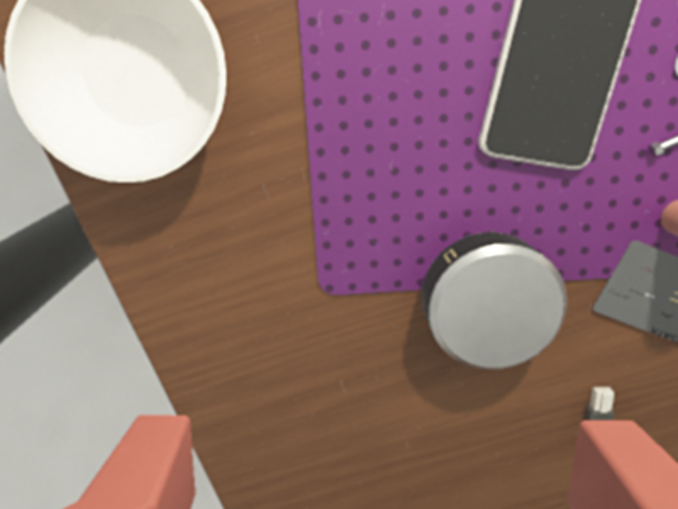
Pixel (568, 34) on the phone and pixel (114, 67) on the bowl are 268 millimetres apart.
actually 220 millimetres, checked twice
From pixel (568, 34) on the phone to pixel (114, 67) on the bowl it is 220 millimetres.
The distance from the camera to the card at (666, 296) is 317 millimetres.
